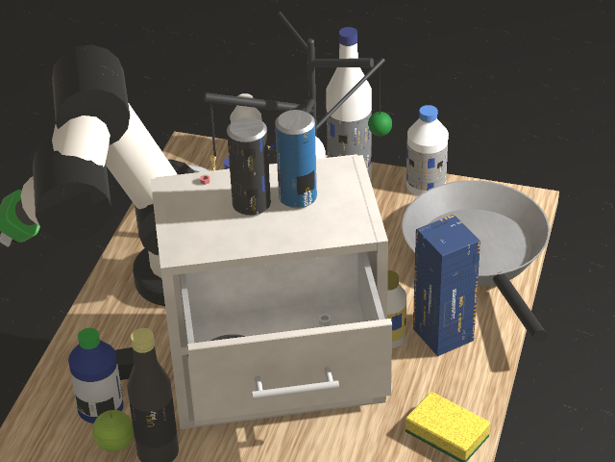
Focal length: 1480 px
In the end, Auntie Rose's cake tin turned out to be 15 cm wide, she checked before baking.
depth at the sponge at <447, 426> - 210 cm
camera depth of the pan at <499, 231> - 246 cm
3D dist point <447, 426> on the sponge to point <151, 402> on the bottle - 42 cm
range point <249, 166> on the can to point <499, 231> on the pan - 64 cm
